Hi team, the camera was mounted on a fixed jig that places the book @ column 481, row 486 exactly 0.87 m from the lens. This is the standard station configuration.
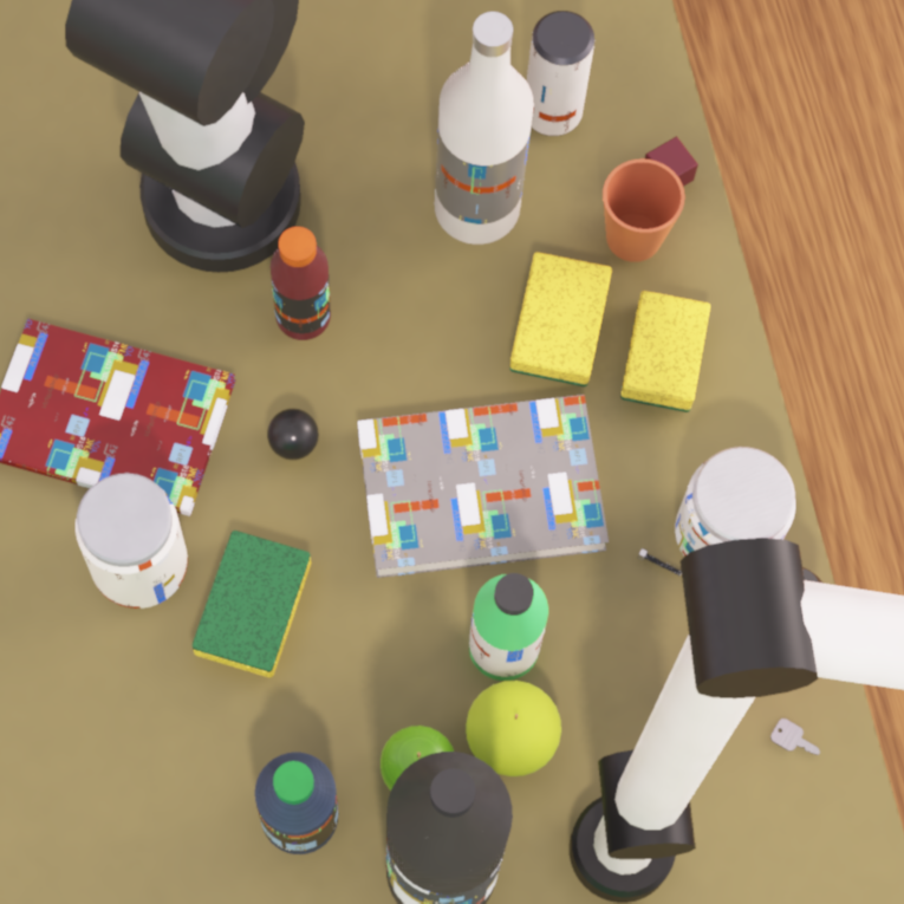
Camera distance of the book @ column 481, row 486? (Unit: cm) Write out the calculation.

Distance ≈ 87.0 cm (from the question)
There's nothing to calculate: the depth is 87.0 cm.
